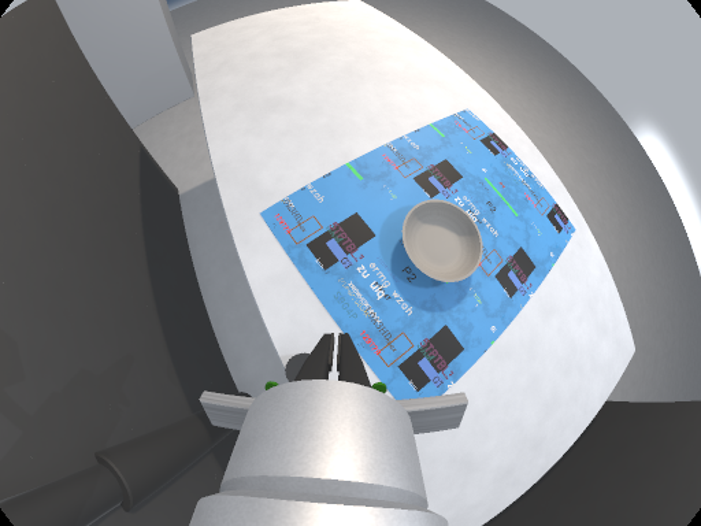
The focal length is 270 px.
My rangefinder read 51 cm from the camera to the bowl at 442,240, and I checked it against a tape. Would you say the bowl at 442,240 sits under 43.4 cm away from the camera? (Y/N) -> N
